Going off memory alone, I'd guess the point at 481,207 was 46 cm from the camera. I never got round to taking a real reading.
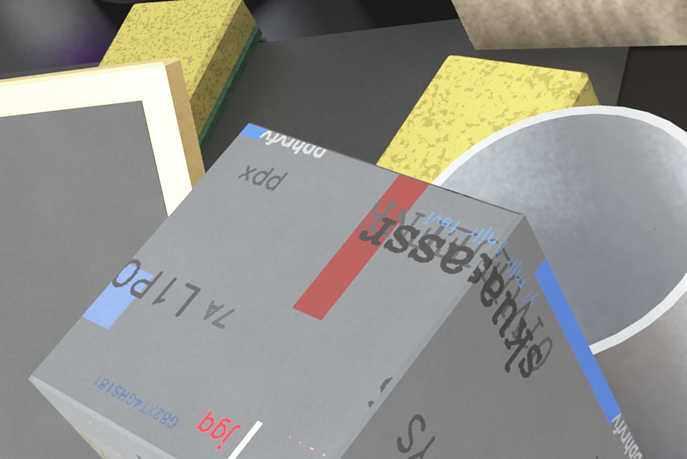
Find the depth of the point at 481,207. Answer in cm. 27.4 cm
